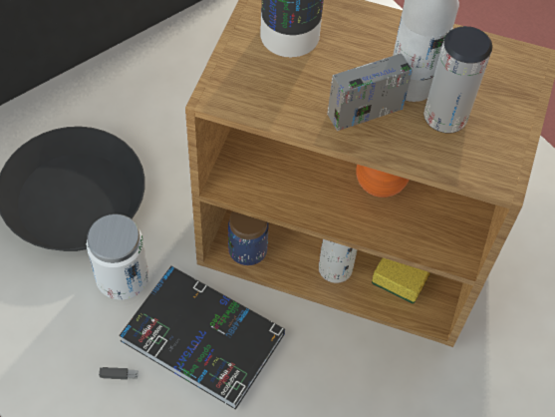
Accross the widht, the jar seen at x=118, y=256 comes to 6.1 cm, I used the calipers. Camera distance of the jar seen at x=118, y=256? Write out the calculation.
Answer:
Actual size ~ 6.1 cm (given)
Edges: (91, 261), (145, 252)
Size in the image = sqrt((145 - 91)**2 + (261 - 252)**2) = 55 px
Focal length ~ 940 px
Depth = focal length * actual size / size in the image = 940 * 6.1 / 55 = 104.3 cm
